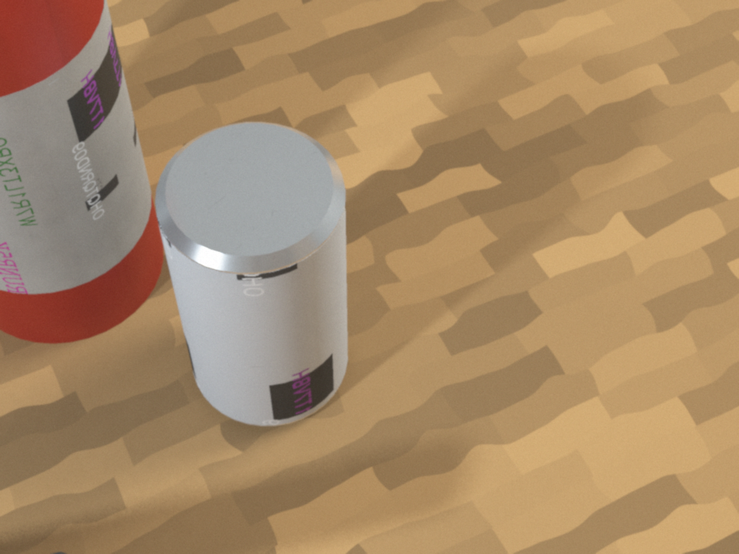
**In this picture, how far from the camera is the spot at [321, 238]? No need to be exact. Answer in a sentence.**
The spot at [321, 238] is at a depth of 41 cm.

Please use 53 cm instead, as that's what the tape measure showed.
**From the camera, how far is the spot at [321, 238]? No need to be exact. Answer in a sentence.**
Seen from the camera, the spot at [321, 238] lies at a depth of 53 cm.

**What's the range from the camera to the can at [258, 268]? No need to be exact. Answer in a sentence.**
The depth at the can at [258, 268] is 52 cm.

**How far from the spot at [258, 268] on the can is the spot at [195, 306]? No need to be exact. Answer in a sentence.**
From the spot at [258, 268] on the can to the spot at [195, 306] it is 5 cm.

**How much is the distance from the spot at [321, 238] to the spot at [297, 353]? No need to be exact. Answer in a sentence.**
Measured in 3D, the distance from the spot at [321, 238] to the spot at [297, 353] is 8 cm.

